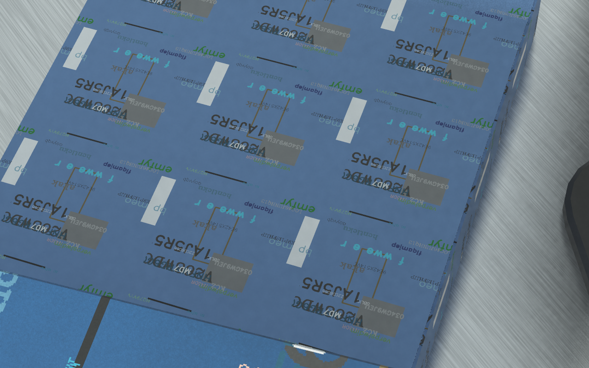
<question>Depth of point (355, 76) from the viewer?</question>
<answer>54 centimeters</answer>
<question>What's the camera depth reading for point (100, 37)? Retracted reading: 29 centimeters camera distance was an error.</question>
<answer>56 centimeters</answer>
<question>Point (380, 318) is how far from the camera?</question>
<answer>49 centimeters</answer>
